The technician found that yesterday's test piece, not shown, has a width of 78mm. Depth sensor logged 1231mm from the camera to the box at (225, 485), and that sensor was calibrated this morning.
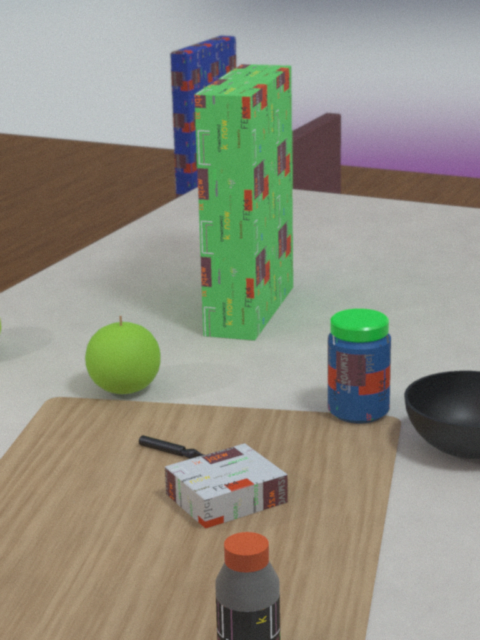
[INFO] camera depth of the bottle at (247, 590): 973mm
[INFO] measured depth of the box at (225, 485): 1231mm
